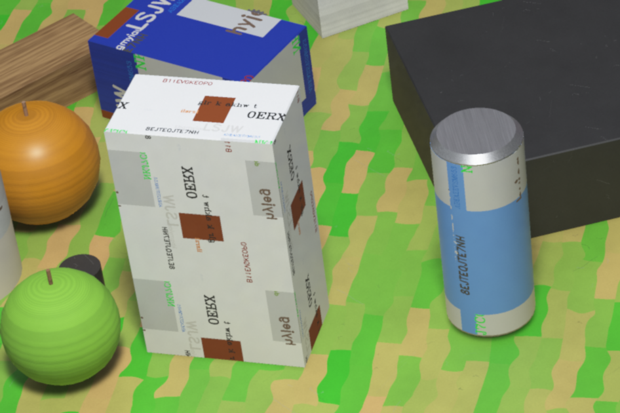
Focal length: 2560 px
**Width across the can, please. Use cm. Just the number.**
5

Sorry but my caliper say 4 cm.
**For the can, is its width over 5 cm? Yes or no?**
no

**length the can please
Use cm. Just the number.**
11

